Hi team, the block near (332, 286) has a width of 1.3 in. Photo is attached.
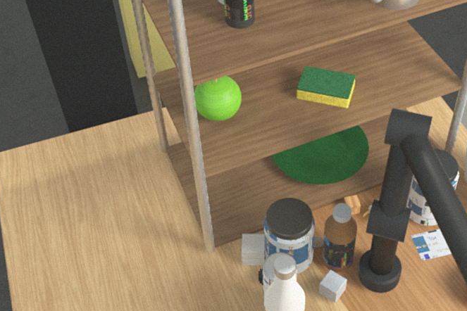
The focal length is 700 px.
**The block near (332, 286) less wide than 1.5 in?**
yes

